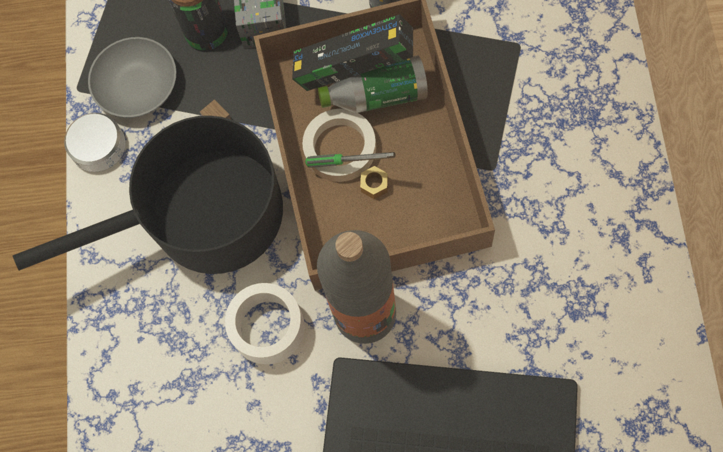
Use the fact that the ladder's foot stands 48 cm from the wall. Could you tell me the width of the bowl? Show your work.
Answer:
Depth ≈ 154.5 cm
Opposite edges: (88, 77), (175, 77)
Apparent size = 175 − 88 = 87 px
Focal length ≈ 1010 px
Real size = depth × apparent size ÷ focal length = 154.5 × 87 ÷ 1010 = 13.3 cm
